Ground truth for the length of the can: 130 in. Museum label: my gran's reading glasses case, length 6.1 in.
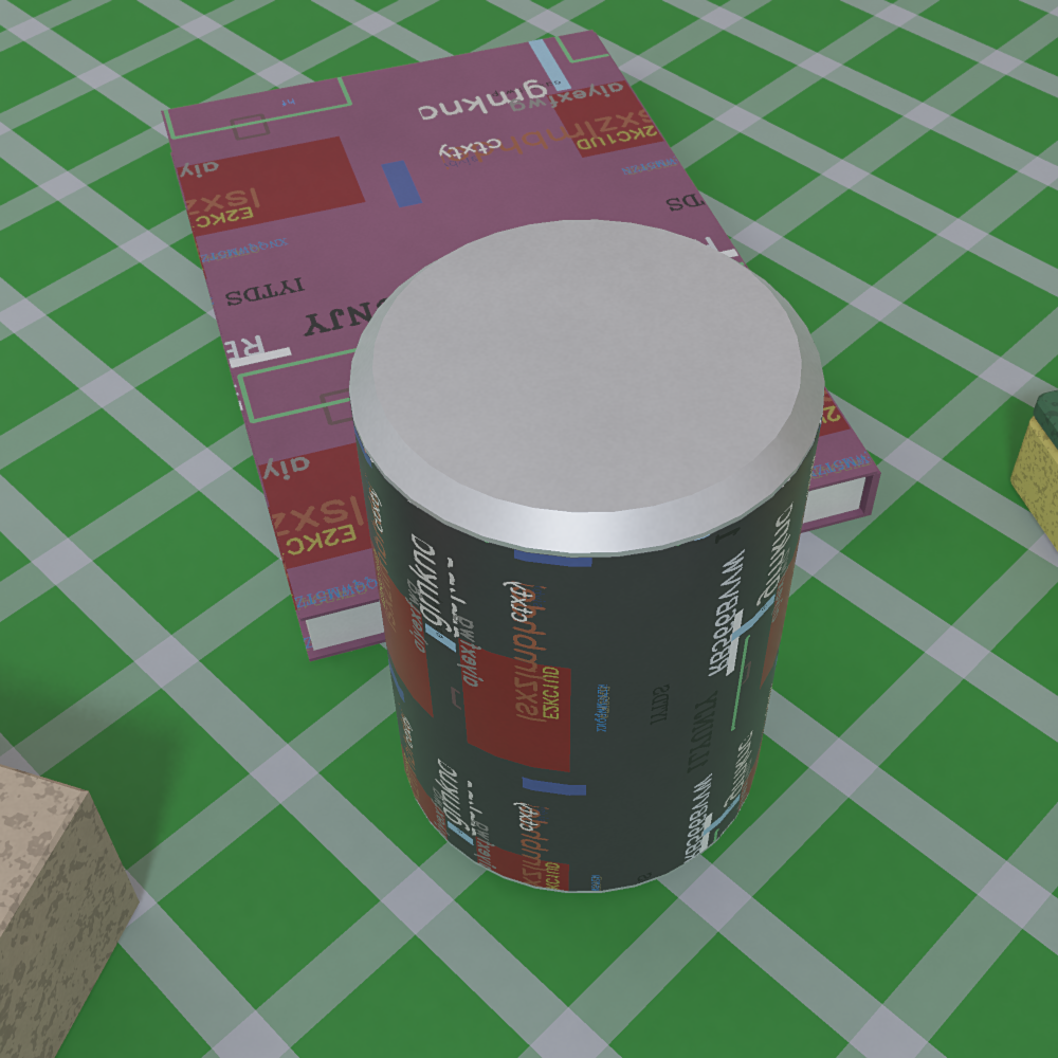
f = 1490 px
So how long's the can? I think there's been a mix-up: it looks like 4.9 in, not 130 in.
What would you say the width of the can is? Approximately 2.8 in.
